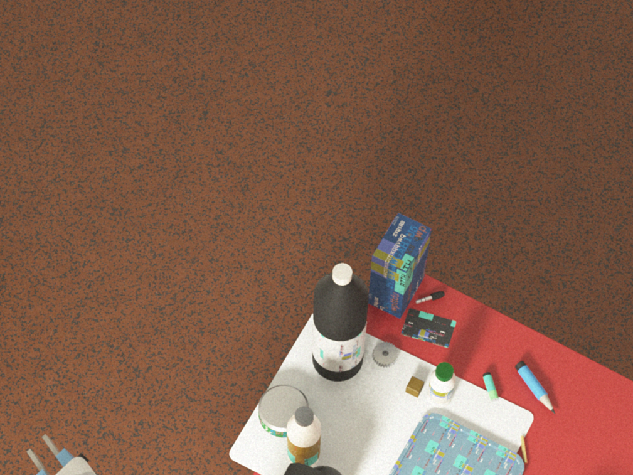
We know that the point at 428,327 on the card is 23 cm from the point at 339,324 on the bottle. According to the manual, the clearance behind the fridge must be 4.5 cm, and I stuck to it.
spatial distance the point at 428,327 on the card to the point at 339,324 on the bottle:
23 cm
